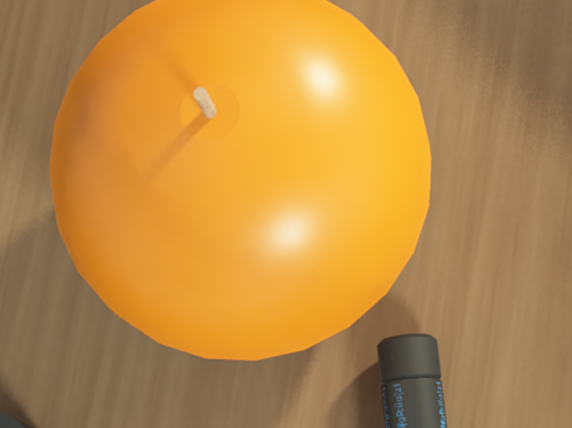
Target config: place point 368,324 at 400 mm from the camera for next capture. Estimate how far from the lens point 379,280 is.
312 mm.
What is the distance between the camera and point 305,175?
293 mm.
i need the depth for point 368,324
355 mm.
